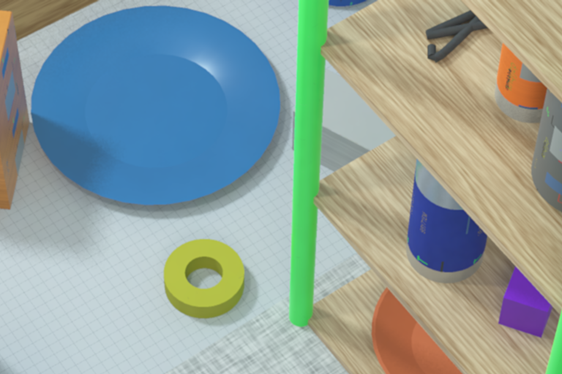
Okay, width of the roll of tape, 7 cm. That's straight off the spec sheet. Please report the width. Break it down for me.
Real size = 7.0 cm (as stated)
There's nothing to calculate: the width is 7.0 cm.
